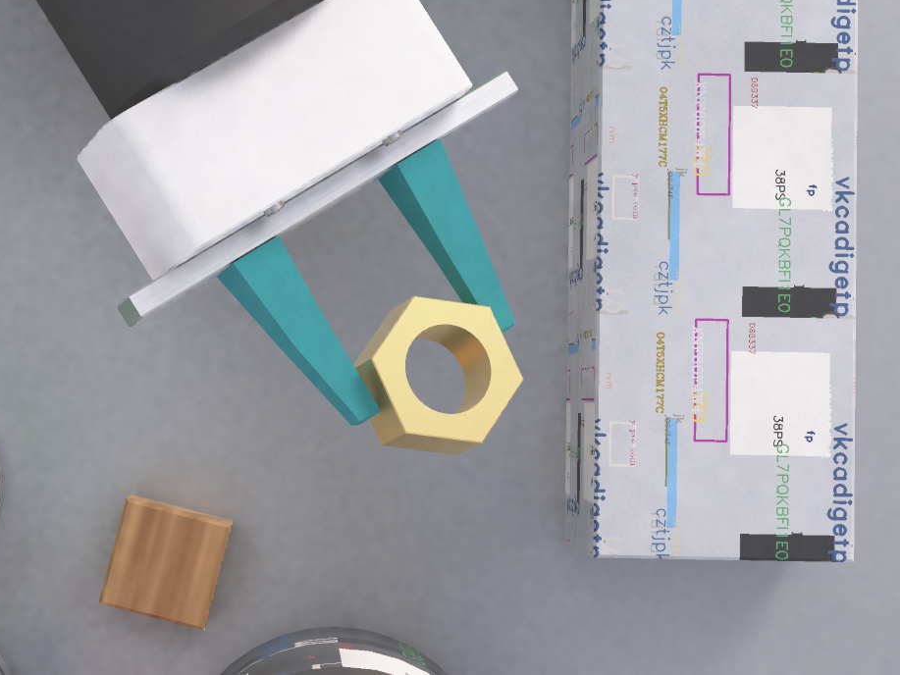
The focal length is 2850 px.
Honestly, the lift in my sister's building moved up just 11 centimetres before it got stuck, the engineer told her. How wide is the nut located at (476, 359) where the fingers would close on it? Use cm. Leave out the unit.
3
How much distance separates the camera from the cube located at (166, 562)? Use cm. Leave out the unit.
75
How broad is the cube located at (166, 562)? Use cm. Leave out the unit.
3
